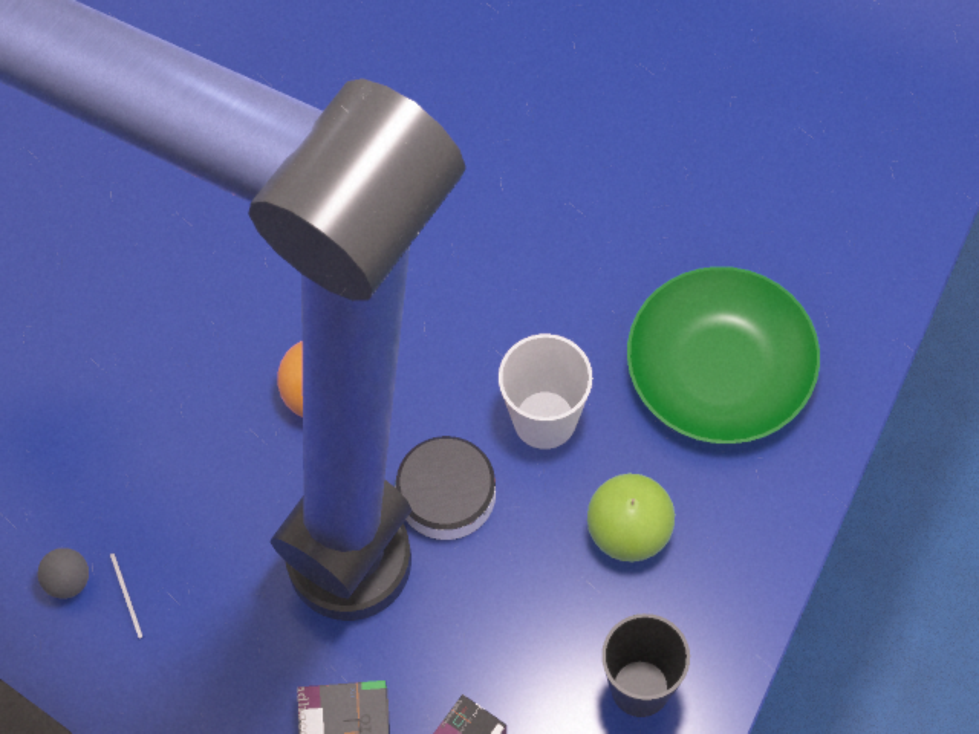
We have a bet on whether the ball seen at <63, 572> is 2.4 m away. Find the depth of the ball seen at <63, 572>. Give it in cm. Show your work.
Real size ~ 4.1 cm
Opposite edges: (45, 555), (80, 590)
Size in the image = sqrt((80 - 45)**2 + (590 - 555)**2) = 49 px
Focal length ~ 2270 px
Depth = focal length * real size / size in the image = 2270 * 4.1 / 49 = 189.9 cm
